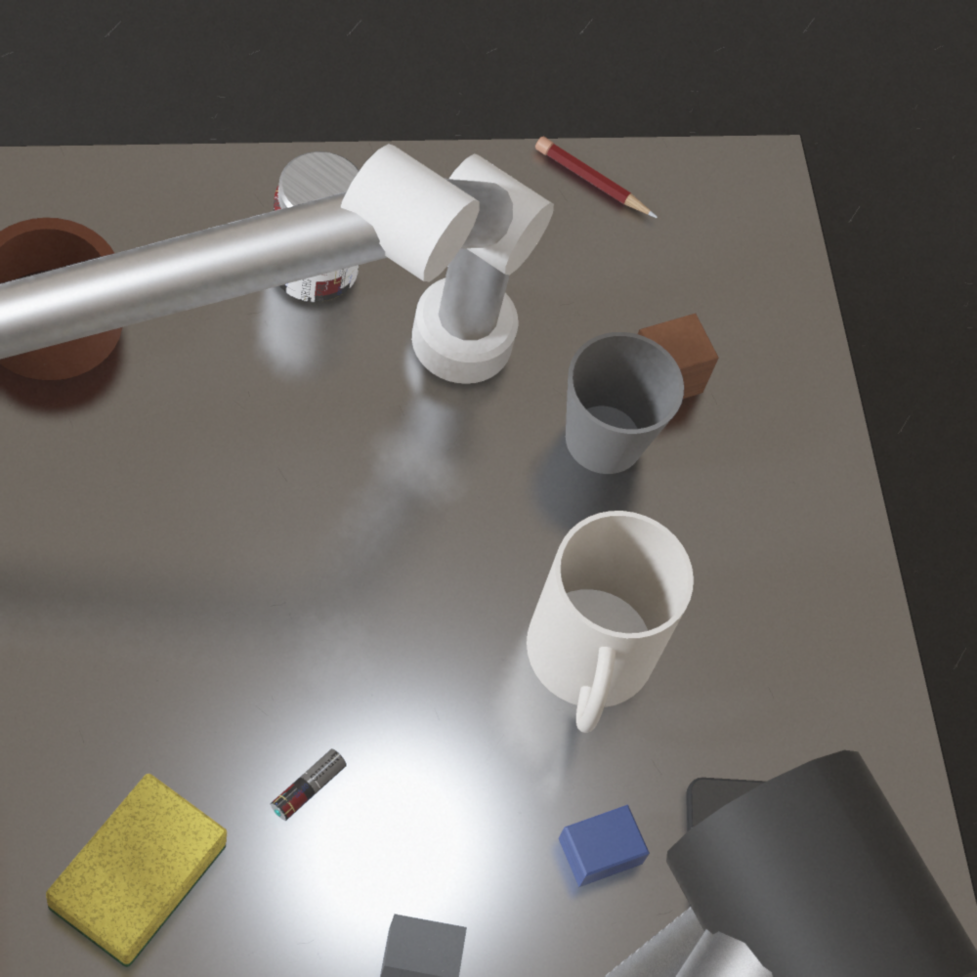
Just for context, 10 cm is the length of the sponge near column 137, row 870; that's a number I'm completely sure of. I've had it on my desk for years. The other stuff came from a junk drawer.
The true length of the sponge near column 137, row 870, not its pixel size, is 10 cm.
